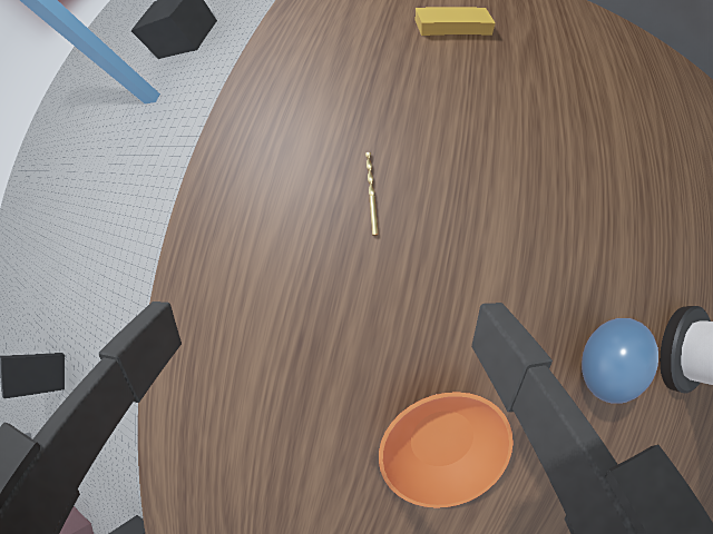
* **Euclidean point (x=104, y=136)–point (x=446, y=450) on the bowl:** 241.7 cm
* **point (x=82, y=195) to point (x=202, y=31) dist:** 131.9 cm
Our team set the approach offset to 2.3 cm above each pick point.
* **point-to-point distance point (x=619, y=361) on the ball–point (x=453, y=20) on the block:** 34.5 cm
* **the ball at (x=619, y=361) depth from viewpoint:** 14.4 cm
